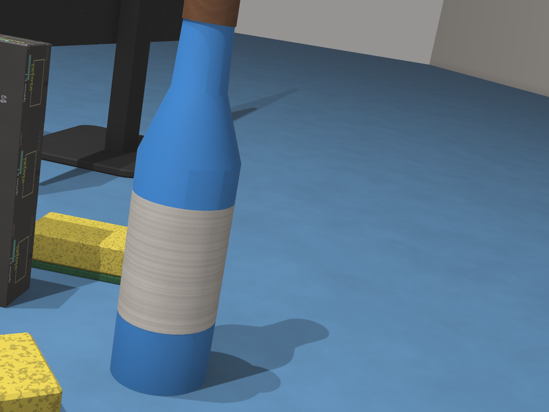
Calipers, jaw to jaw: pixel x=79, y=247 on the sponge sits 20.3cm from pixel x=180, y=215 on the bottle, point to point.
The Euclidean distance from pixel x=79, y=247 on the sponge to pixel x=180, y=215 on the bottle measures 20.3cm.
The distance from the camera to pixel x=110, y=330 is 51.1cm.
